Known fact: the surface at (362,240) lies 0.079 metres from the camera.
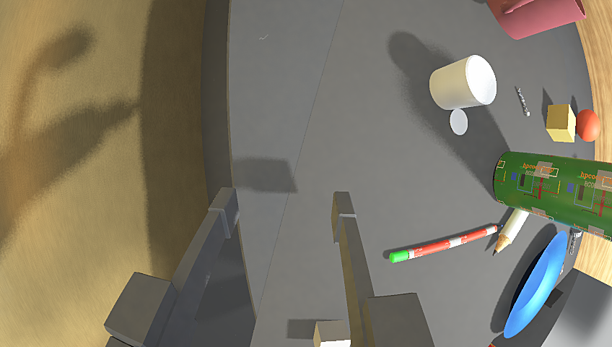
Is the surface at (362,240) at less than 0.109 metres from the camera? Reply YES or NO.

YES

